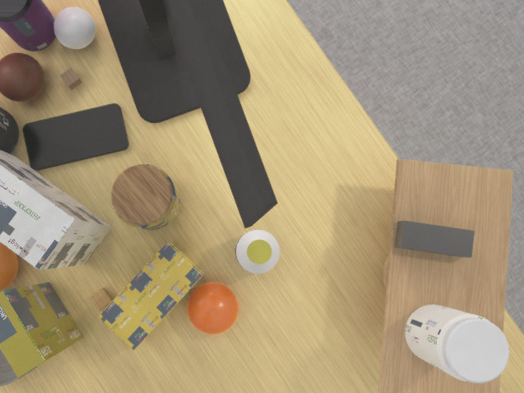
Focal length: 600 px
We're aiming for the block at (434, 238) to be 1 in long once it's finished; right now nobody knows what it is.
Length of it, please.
3 in.
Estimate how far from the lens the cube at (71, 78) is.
33 in.
